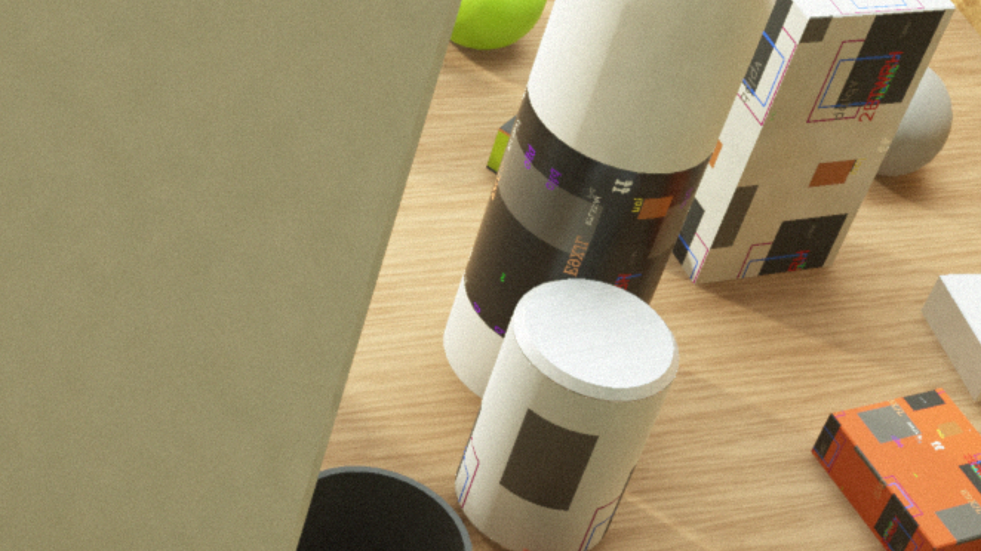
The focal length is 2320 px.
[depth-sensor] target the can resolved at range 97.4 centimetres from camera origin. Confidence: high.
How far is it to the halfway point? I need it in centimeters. 48.7 cm.
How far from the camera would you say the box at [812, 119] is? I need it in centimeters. 114.4 cm.
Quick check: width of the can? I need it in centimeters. 7.2 cm.
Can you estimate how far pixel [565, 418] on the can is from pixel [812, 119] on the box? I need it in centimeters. 26 cm.
